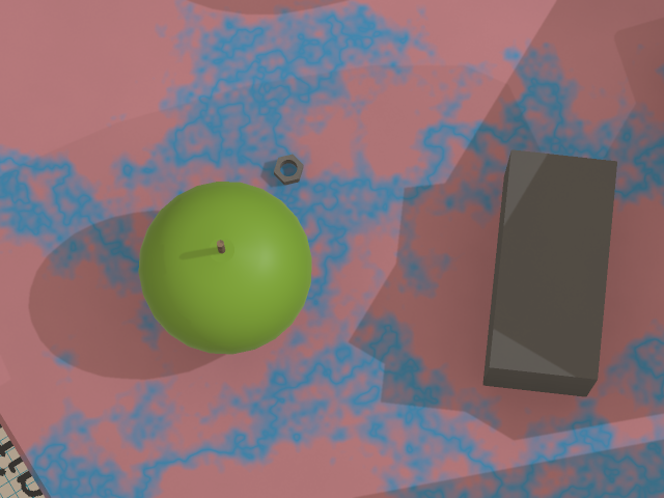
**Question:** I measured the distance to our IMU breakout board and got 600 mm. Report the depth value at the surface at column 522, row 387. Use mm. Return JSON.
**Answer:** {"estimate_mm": 843}

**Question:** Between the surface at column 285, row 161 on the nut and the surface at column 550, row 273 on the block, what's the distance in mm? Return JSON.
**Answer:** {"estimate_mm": 111}

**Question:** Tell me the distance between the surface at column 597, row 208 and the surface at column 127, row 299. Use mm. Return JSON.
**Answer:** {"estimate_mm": 174}

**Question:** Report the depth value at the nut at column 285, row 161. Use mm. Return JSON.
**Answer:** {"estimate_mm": 864}

